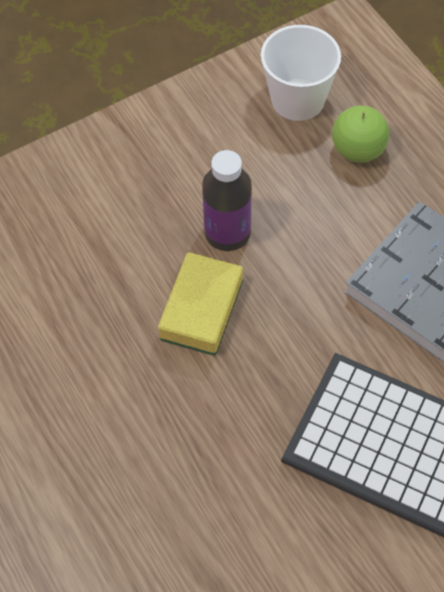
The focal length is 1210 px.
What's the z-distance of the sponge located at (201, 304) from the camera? Approx. 126.7 centimetres.
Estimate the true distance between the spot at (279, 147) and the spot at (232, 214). Approx. 16.7 centimetres.
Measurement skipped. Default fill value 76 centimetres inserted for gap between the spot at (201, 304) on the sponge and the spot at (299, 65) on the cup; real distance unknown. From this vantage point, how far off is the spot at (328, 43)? Approx. 138.4 centimetres.
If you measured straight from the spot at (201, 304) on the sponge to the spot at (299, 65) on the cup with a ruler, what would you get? Approx. 34.5 centimetres.
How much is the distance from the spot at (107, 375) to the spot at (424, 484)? Approx. 34 centimetres.
